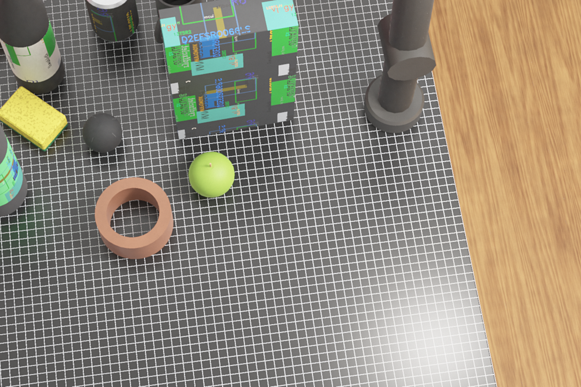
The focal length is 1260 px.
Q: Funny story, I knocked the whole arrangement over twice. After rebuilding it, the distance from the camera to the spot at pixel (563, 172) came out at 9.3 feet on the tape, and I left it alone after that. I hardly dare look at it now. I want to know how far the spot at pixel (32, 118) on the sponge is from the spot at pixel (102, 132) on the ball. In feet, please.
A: Around 0.4 feet
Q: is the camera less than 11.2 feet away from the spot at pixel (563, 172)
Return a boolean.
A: True
